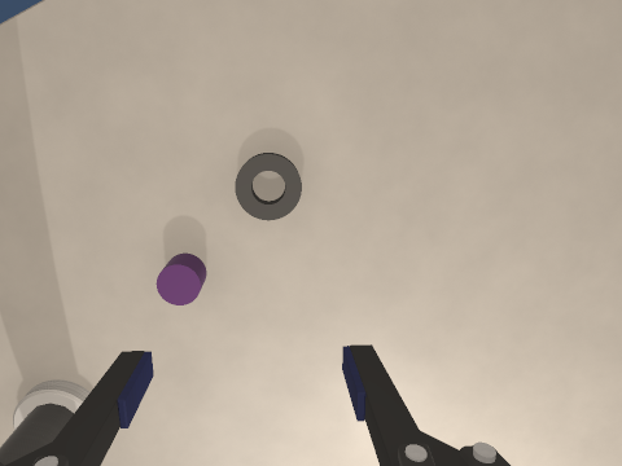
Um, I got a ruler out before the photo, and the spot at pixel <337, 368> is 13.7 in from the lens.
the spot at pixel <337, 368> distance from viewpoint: 13.7 in
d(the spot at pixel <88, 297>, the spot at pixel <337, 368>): 8.2 in
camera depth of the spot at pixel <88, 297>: 12.4 in
